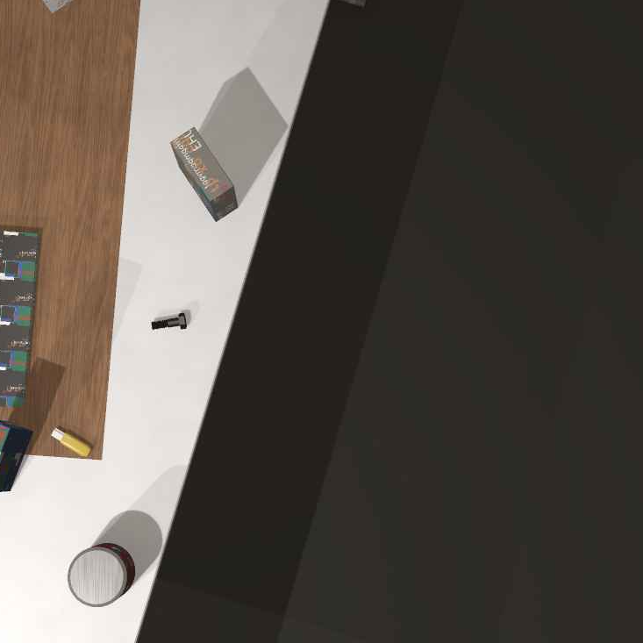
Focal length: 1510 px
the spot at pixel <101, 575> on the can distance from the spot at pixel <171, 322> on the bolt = 0.35 metres
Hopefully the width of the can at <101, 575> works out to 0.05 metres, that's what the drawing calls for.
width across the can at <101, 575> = 0.08 metres
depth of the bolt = 2 metres
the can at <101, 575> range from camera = 1.87 metres
